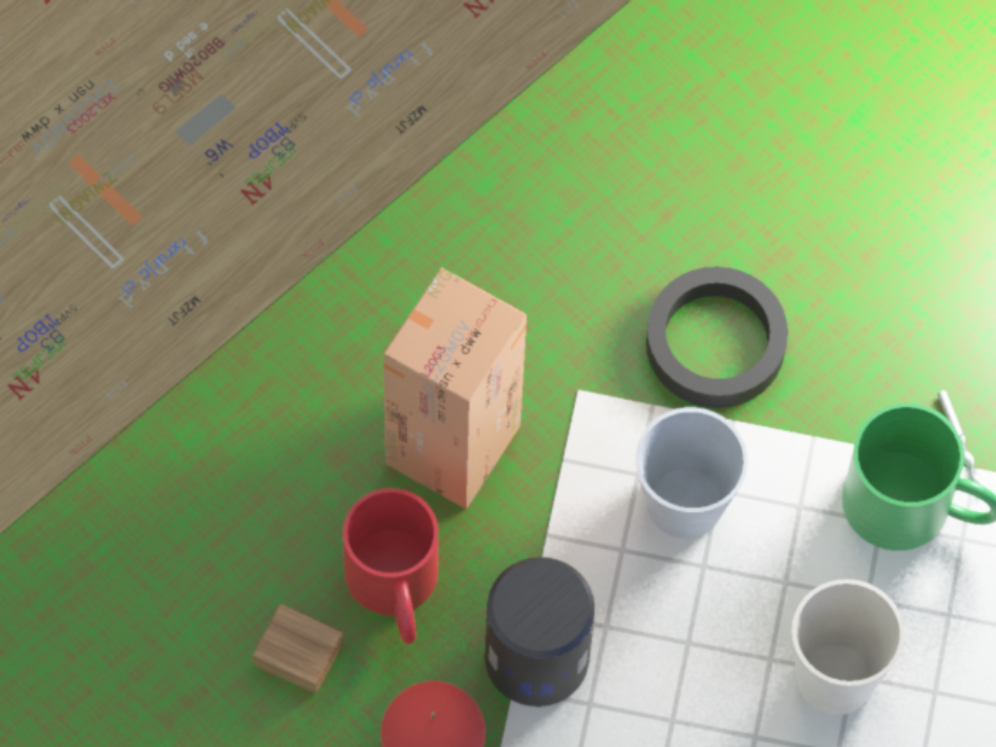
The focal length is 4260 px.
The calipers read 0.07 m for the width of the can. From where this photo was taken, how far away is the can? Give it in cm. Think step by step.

True size: about 7.0 cm (your figure)
Edge pixels: (485, 629), (591, 634)
Size in pixels = sqrt((591 - 485)^2 + (634 - 629)^2) = 106 px
Distance from the camera = focal length * true size / size in pixels = 4260 * 7.0 / 106 = 281.3 cm
